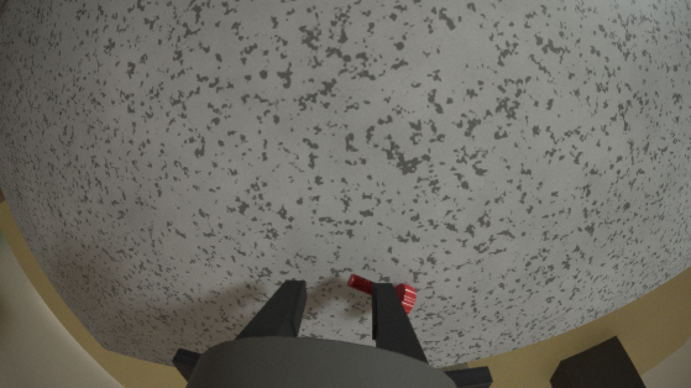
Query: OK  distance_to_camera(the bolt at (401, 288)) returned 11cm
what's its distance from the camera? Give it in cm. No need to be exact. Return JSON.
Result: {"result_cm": 11}
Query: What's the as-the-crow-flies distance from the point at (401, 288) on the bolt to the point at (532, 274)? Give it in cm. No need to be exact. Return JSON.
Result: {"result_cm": 6}
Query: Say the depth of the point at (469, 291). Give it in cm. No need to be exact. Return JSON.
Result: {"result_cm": 11}
